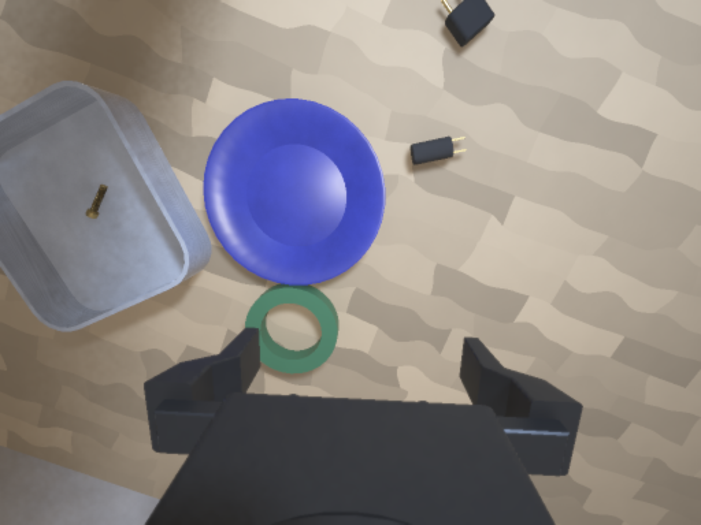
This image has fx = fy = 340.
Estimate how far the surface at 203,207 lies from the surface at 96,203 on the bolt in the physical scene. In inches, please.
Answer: 4.9 inches
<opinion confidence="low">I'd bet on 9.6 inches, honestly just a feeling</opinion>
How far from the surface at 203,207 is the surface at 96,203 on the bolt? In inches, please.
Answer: 4.9 inches
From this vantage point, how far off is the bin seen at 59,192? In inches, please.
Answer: 16.2 inches
